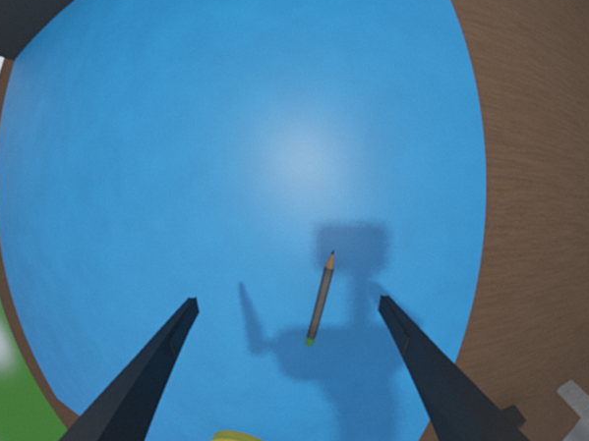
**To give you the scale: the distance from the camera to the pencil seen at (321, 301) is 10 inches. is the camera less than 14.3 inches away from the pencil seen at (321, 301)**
Yes.

